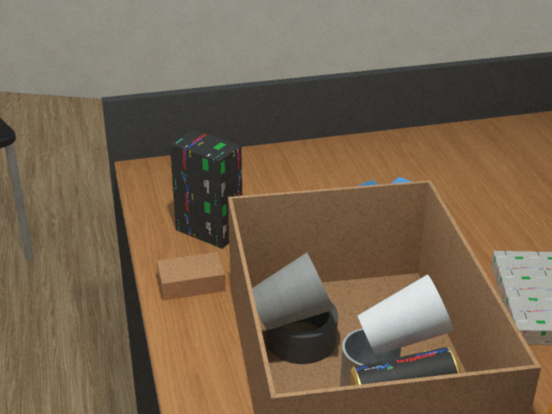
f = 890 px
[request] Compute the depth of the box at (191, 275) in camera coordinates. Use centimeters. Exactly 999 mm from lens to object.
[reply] 99.9 centimetres
